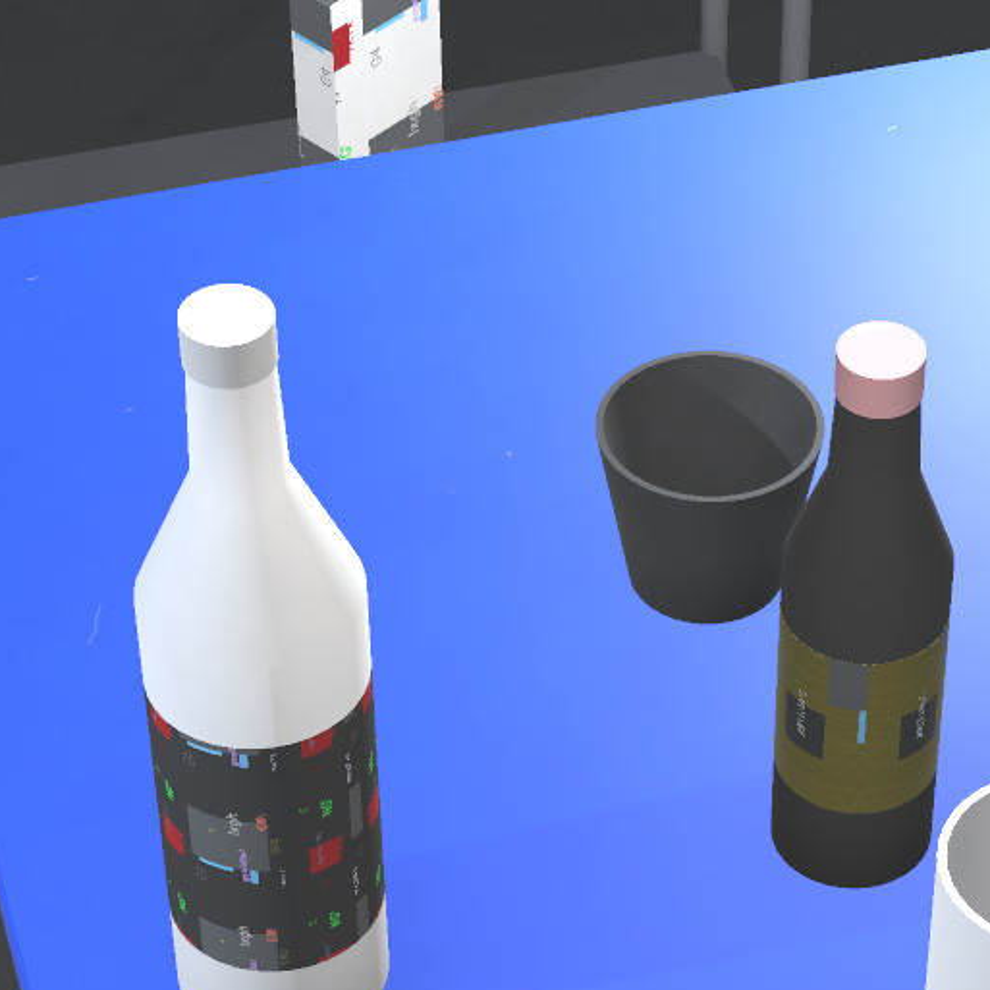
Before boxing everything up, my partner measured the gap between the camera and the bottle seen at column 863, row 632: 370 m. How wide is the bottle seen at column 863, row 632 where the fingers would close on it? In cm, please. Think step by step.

370 m can't be right, so I'll go by the picture.
Depth ≈ 139.8 cm
Edge pixels: (780, 600), (949, 608)
Size in the image = √((949 − 780)² + (608 − 600)²) = 169 px
Focal length ≈ 4040 px
True size = depth × size in the image / focal length = 139.8 × 169 / 4040 = 5.8 cm
